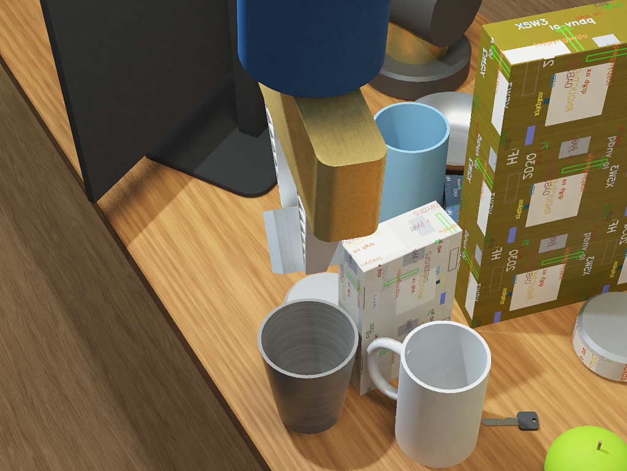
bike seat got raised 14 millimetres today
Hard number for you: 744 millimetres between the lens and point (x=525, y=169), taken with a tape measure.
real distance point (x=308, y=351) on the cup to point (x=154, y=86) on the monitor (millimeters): 268
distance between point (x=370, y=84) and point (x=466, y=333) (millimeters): 428
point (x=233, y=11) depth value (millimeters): 934
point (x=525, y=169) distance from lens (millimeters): 744
